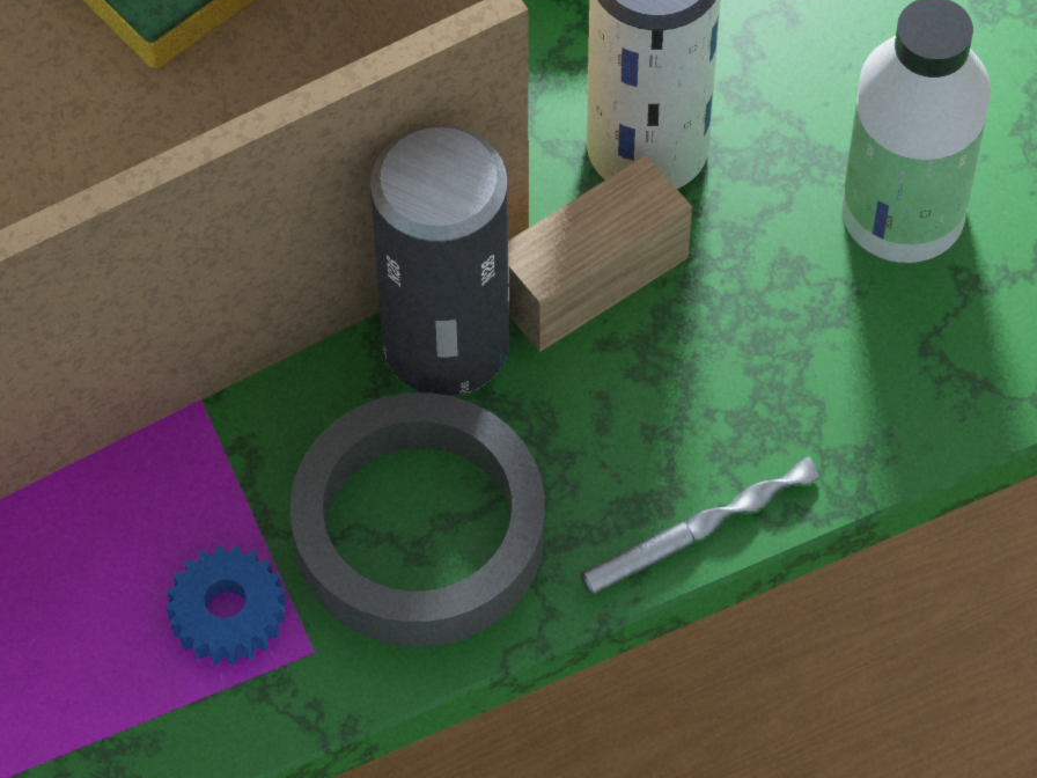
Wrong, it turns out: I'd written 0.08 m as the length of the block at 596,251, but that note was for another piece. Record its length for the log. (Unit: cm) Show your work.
Distance from the camera ≈ 141.9 cm
Edges: (510, 305), (682, 196)
Apparent size = √((682 - 510)² + (305 - 196)²) = 204 px
Focal length ≈ 3410 px
True size = distance from the camera · apparent size / focal length = 141.9 · 204 / 3410 = 8.5 cm
